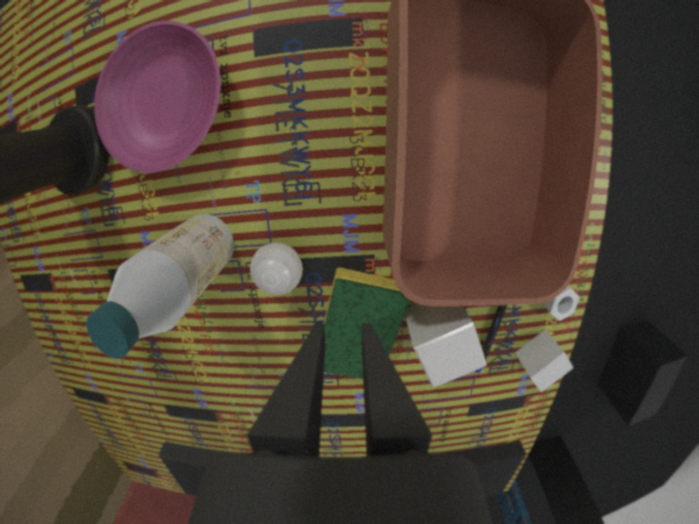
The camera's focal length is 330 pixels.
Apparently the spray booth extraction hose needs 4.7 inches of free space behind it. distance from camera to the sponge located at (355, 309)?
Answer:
Approximately 10.8 inches.
